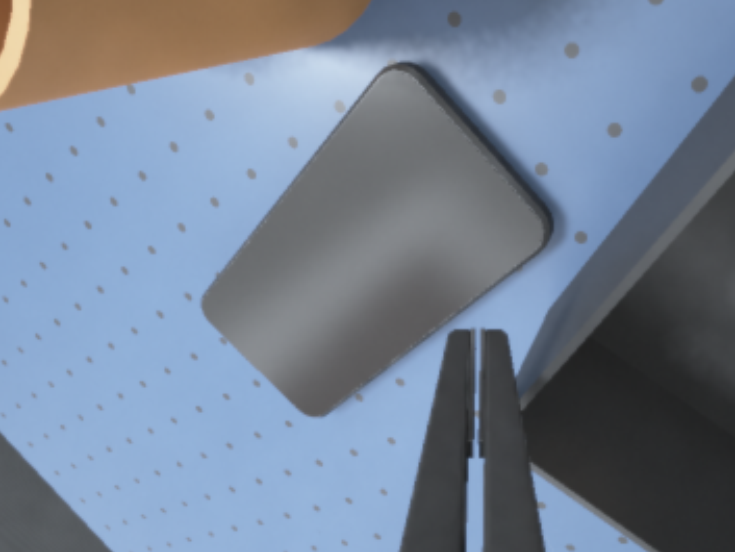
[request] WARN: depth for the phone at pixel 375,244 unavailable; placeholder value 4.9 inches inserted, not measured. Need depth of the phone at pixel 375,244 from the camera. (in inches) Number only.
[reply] 8.1
